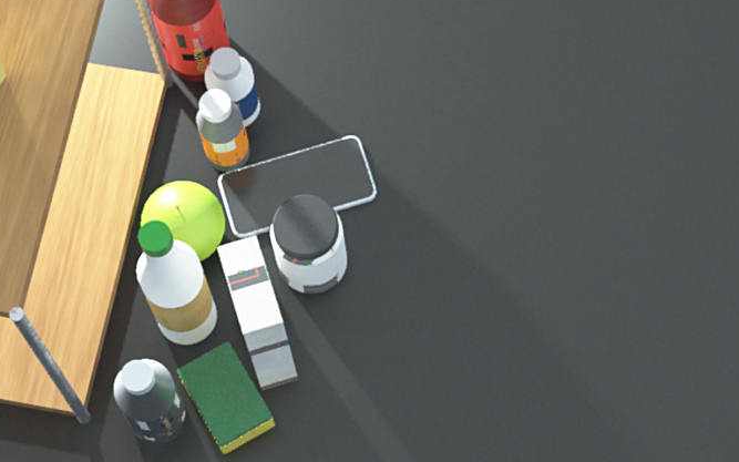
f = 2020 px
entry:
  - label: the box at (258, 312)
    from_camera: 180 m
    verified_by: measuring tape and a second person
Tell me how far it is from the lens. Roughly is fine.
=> 180 m can't be right. It looks like about 1.8 m.
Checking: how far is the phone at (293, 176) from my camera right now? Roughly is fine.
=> 2.1 m
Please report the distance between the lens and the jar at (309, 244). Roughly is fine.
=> 1.9 m
